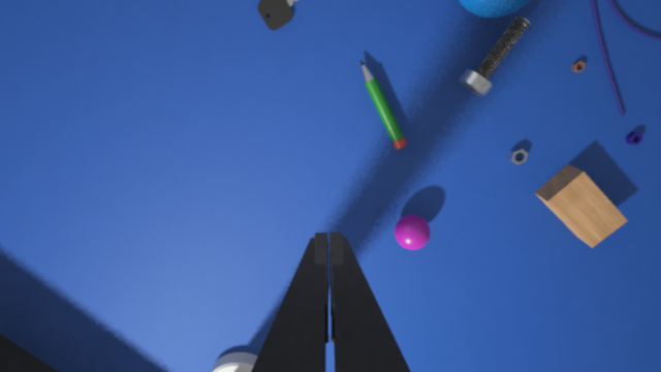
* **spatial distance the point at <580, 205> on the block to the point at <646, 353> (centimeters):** 30.5
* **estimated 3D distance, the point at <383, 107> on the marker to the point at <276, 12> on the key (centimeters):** 13.7
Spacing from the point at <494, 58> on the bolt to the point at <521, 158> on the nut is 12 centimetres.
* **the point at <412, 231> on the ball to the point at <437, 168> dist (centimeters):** 7.7
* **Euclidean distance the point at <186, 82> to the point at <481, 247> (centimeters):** 38.8
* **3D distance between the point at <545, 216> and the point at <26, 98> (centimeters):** 58.7
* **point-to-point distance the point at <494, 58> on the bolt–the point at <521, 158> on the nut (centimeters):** 12
